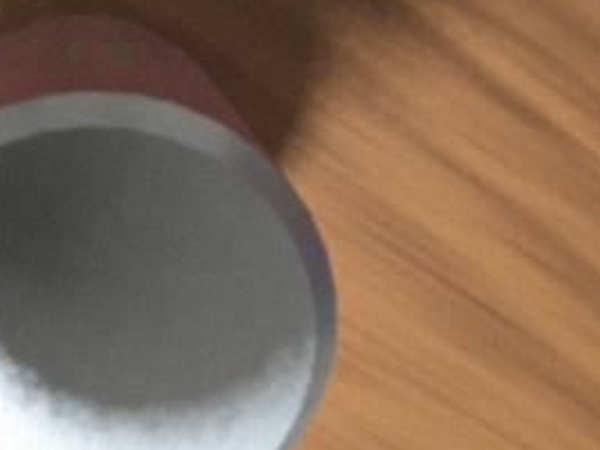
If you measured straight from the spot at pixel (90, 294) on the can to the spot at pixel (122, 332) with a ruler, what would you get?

~8 millimeters

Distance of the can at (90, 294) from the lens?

~159 millimeters

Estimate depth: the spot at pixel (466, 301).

~294 millimeters

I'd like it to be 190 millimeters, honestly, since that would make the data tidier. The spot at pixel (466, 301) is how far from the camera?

~294 millimeters

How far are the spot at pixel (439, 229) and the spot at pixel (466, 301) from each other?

~21 millimeters

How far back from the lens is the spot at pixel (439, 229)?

~287 millimeters

